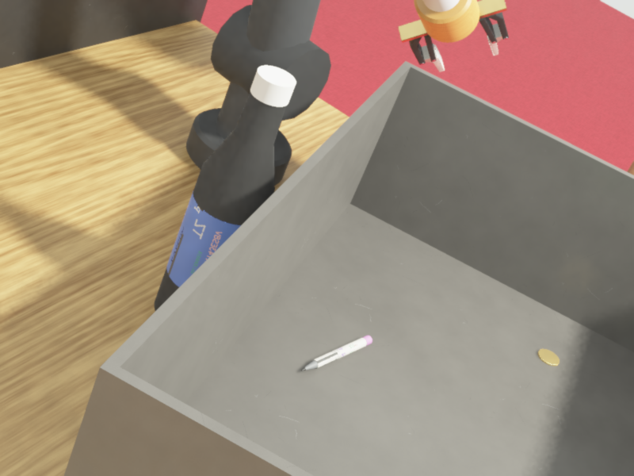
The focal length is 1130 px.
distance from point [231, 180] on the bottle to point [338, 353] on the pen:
197 millimeters
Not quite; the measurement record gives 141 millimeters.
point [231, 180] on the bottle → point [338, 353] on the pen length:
141 millimeters
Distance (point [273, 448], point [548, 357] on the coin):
250 millimeters
